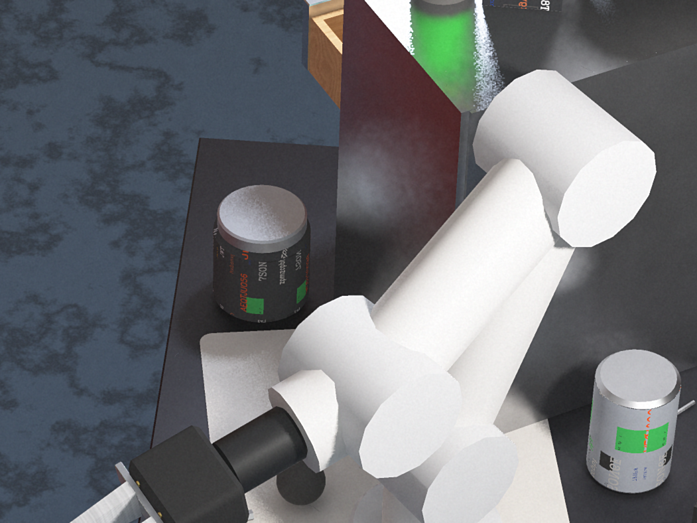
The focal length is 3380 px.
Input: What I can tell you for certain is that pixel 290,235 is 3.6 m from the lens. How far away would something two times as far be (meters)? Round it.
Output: 7.2 m.
